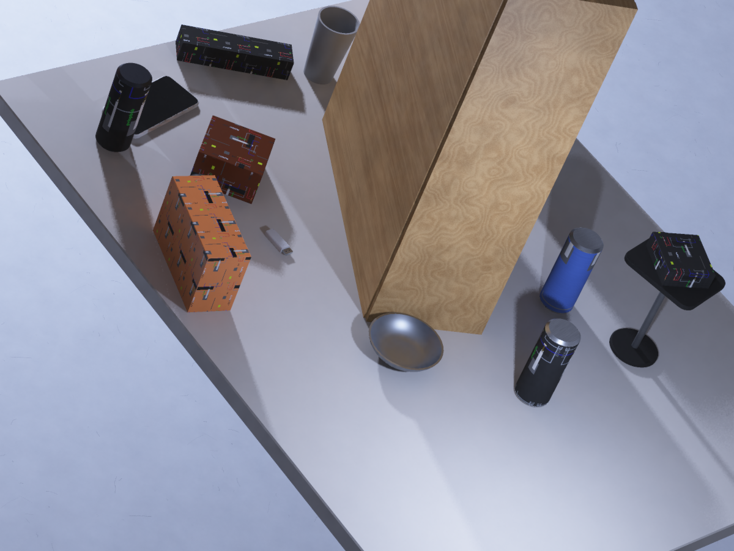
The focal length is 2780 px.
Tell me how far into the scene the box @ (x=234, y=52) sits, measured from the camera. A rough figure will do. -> 4.3 meters.
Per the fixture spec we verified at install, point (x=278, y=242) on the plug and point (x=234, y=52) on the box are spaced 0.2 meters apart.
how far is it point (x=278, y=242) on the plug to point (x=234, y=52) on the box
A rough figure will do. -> 0.2 meters.
